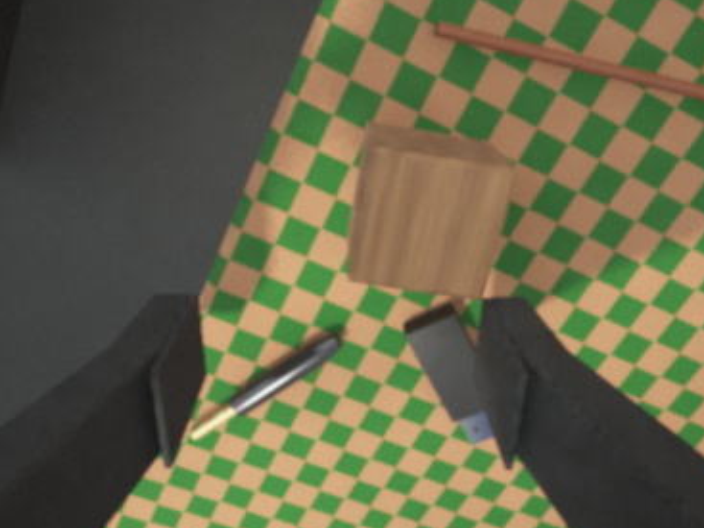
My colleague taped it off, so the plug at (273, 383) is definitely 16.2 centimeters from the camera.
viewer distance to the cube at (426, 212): 11.7 centimeters.
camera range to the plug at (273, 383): 16.2 centimeters.
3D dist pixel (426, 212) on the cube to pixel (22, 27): 78.4 centimeters.
